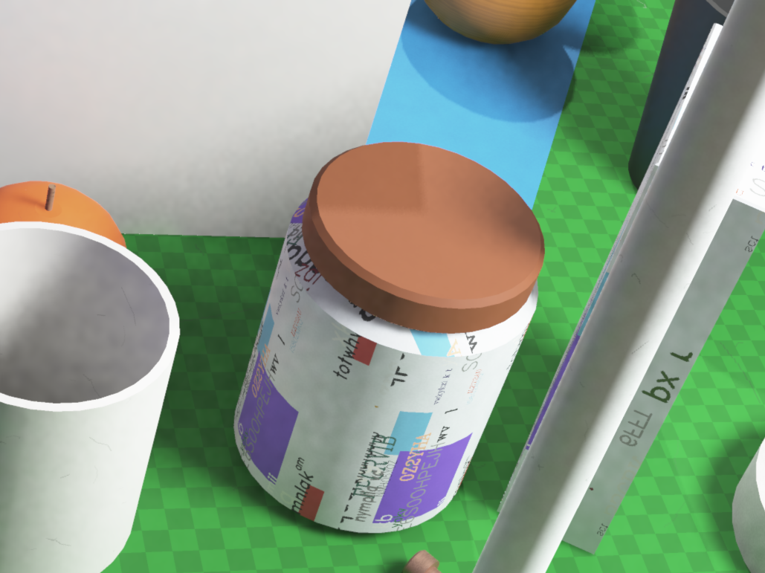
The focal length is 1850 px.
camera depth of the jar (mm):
573
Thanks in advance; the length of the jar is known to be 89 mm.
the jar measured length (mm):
89
